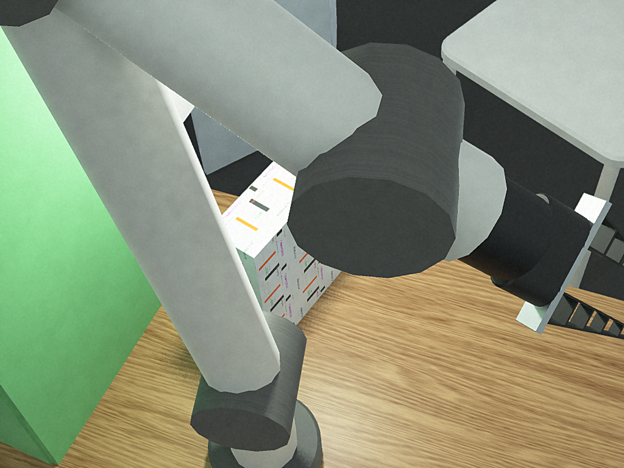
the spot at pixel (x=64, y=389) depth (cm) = 97
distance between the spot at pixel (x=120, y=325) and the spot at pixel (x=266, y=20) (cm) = 65
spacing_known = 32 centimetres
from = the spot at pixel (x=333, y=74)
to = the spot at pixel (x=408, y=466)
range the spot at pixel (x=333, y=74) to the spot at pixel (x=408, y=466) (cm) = 32
